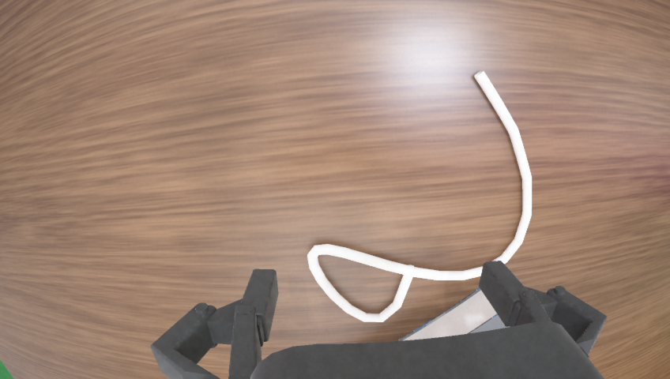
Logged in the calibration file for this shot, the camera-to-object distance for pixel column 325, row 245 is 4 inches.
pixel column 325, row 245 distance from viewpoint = 4 inches.
